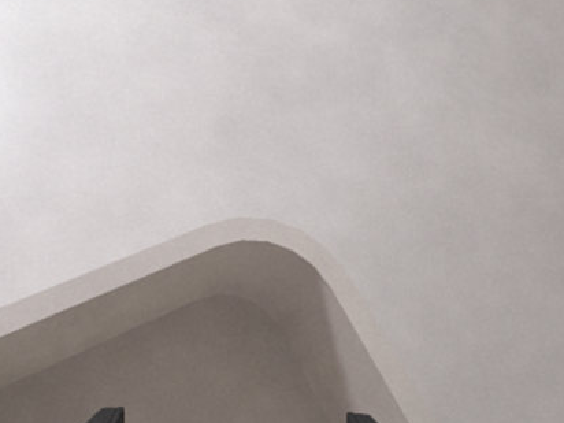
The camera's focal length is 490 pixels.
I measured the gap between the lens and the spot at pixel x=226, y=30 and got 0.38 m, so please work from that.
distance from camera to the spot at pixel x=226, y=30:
0.38 m
